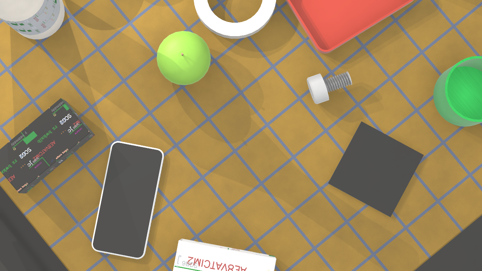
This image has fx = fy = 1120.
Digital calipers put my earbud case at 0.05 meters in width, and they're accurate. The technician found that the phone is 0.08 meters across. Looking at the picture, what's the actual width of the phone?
0.08 meters
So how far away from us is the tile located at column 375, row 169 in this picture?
1.67 meters
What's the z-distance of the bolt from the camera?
1.65 meters
